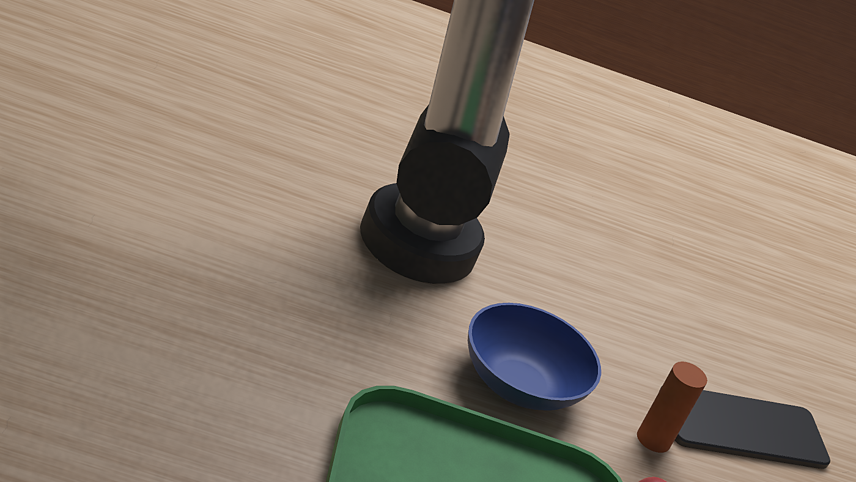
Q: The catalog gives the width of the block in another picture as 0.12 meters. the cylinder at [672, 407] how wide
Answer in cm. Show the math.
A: Depth: about 167.8 cm
Opposite edges: (655, 398), (687, 416)
Size in pixels = sqrt((687 - 655)^2 + (416 - 398)^2) = 37 px
Focal length: about 1910 px
Real size = depth * size in pixels / focal length = 167.8 * 37 / 1910 = 3.3 cm
